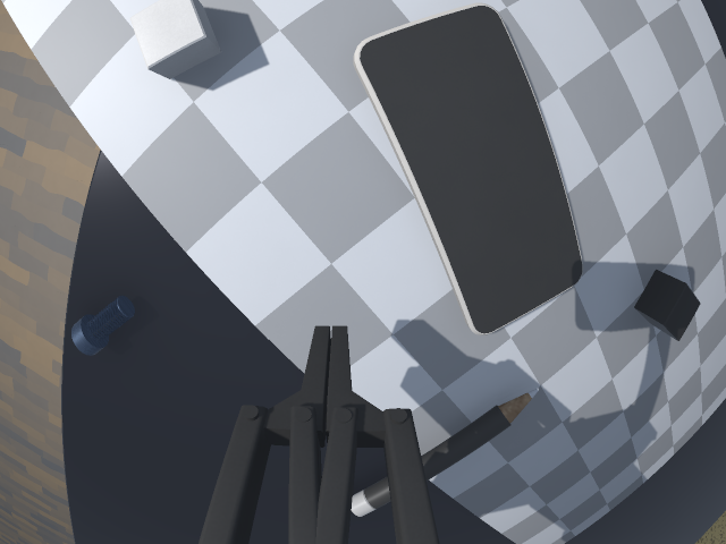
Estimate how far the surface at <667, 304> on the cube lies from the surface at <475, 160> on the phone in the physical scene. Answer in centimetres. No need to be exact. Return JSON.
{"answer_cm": 15}
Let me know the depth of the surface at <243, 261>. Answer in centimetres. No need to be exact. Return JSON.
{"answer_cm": 16}
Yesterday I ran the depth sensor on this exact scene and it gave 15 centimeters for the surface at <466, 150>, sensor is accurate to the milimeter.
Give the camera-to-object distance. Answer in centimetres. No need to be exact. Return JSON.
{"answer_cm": 15}
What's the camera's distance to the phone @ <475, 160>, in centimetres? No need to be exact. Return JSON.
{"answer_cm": 15}
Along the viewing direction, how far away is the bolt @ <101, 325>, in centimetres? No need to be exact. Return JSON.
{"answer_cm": 15}
